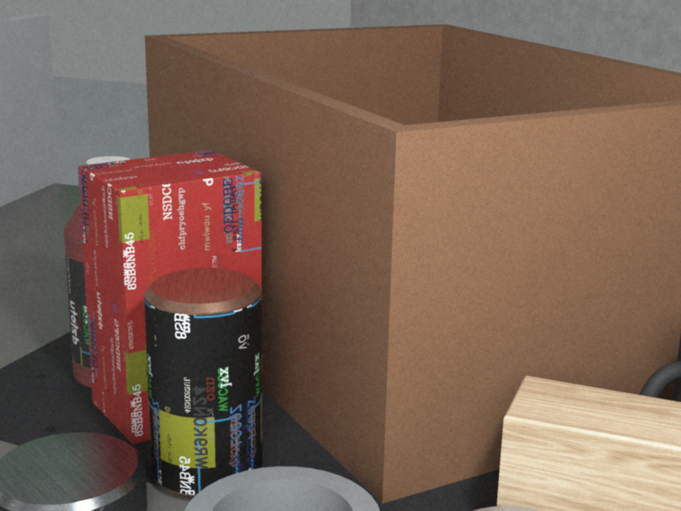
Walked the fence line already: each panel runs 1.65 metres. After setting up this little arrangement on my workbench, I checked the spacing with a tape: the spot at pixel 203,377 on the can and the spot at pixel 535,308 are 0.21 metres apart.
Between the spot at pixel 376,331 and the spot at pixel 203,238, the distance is 0.14 metres.
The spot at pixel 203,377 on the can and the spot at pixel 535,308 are 0.21 metres apart.
